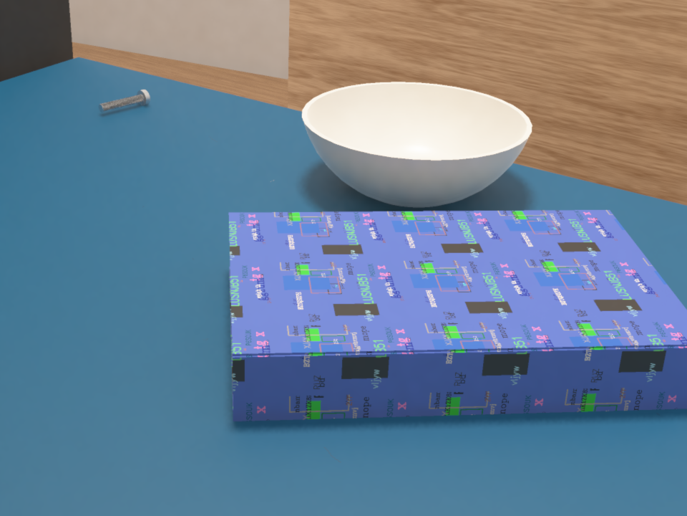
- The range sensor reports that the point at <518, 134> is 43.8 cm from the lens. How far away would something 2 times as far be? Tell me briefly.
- Going by the figure you gave, it's 87.6 cm.
